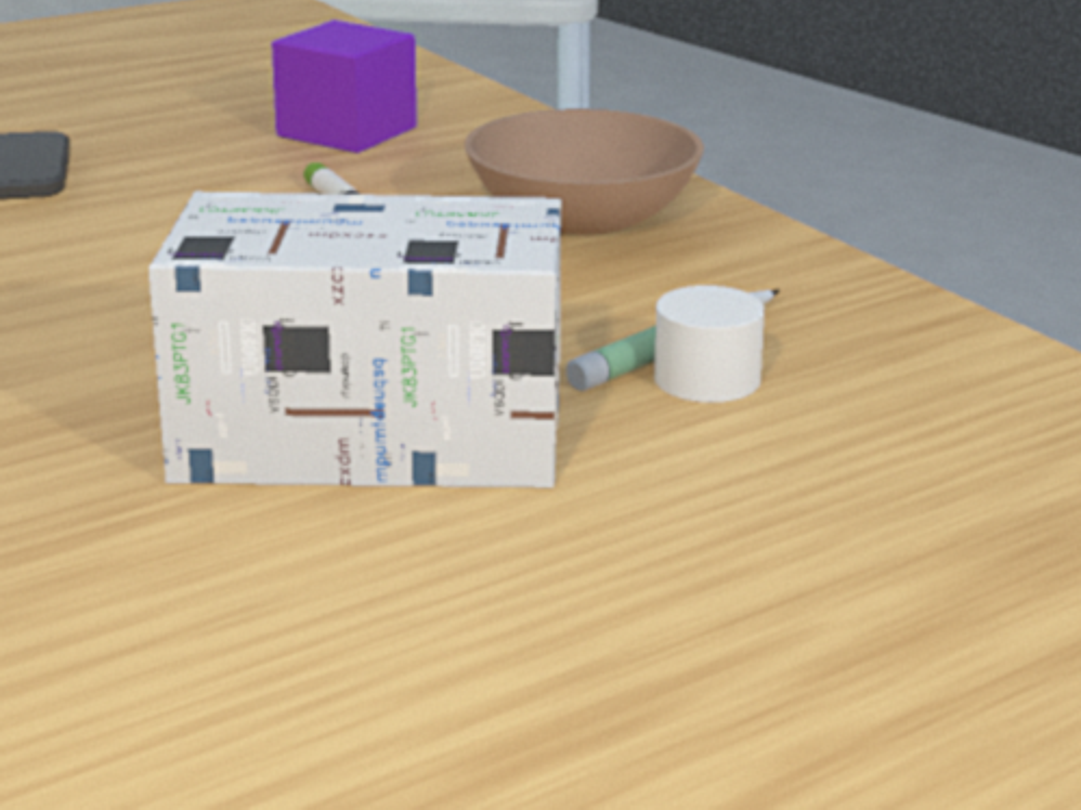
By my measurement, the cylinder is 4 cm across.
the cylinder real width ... 4 cm.
